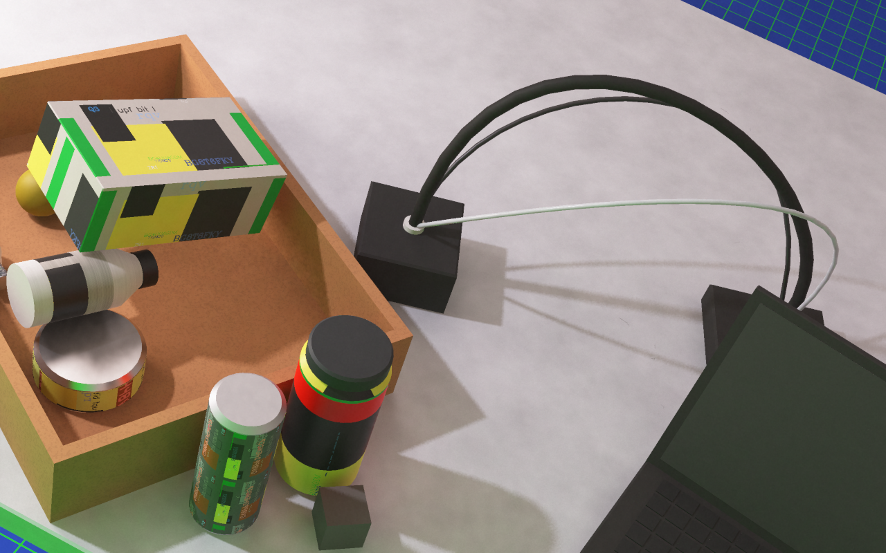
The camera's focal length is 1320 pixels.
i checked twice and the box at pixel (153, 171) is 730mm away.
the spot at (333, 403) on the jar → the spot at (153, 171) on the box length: 171mm
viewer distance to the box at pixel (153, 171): 730mm
